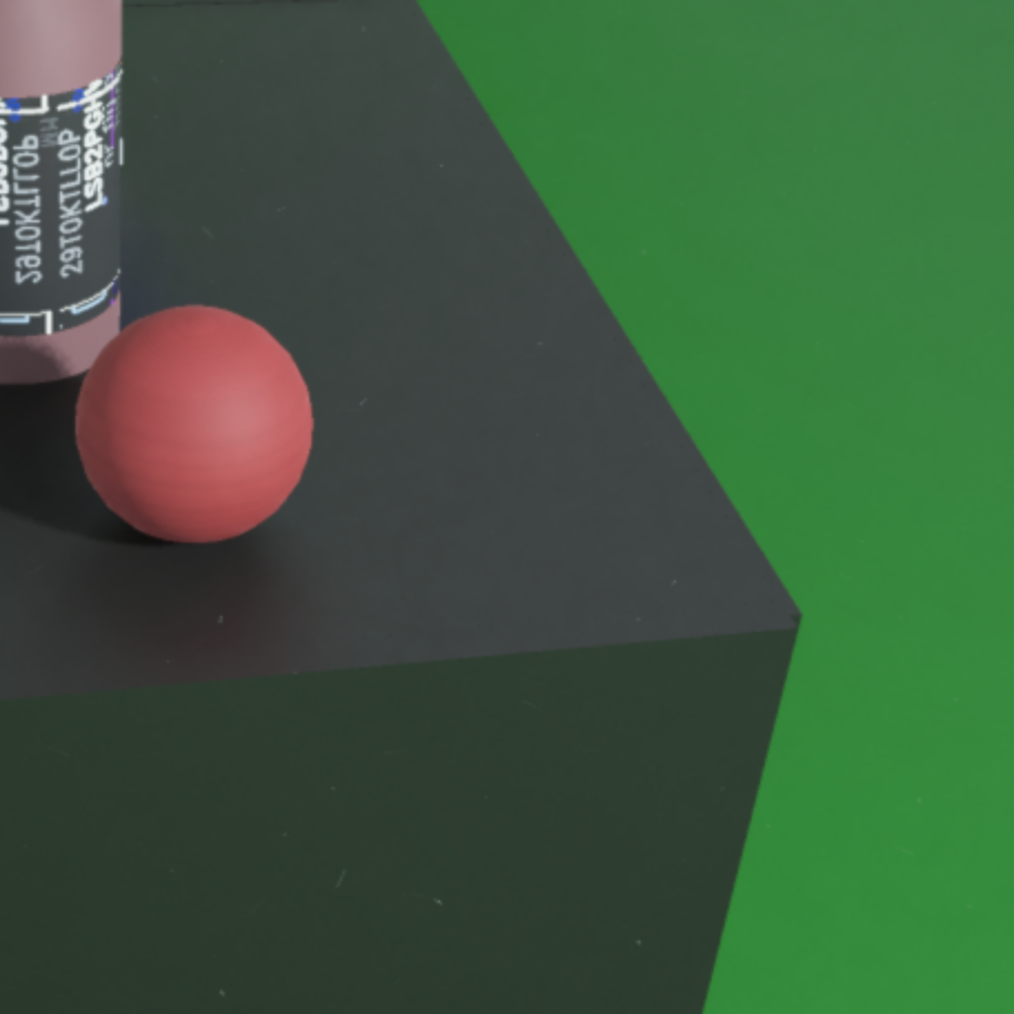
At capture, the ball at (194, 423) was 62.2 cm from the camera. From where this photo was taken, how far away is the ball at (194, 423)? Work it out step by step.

Depth ≈ 62.2 cm (your figure)
No estimate is needed, so the answer is 62.2 cm.
